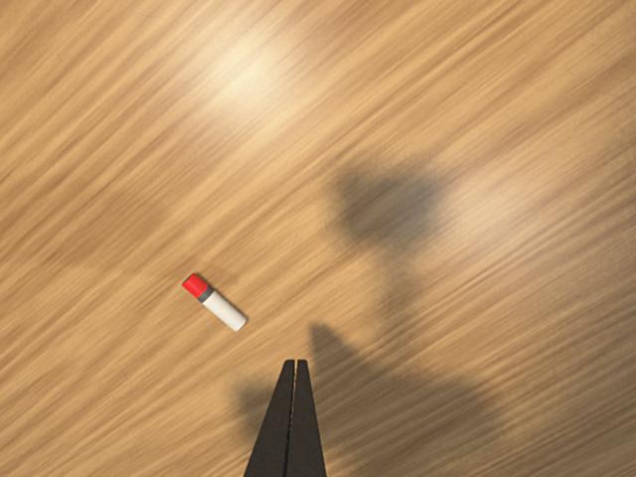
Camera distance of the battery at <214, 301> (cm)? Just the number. 19.1
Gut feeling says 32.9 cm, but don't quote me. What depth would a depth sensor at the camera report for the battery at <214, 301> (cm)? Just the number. 19.1
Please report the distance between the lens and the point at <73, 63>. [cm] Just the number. 15.7
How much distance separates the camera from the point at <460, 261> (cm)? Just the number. 20.1
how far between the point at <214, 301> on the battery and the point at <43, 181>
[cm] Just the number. 11.3
